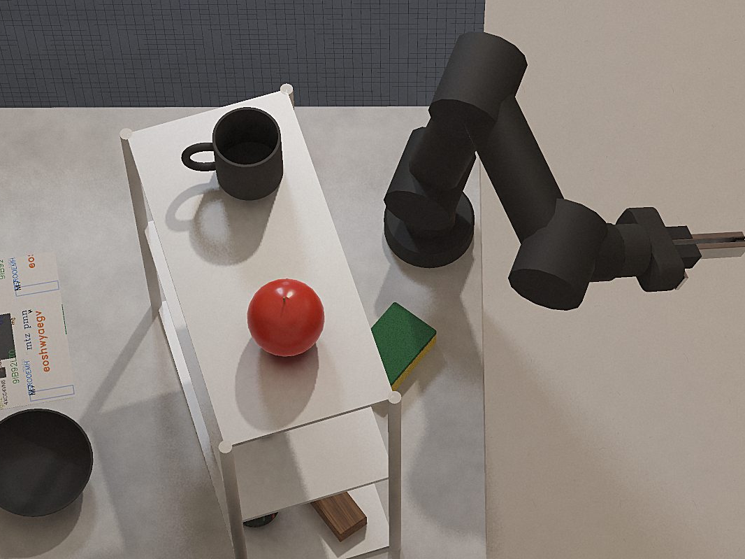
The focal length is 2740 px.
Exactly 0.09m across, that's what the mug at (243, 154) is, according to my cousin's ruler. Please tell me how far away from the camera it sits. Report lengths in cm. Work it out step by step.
Real size ≈ 9.0 cm (your figure)
Endpoints: (218, 180), (278, 126)
Size in the image = √((278 − 218)² + (180 − 126)²) = 81 px
Depth = focal length × real size ÷ size in the image = 2740 × 9.0 ÷ 81 = 304.4 cm
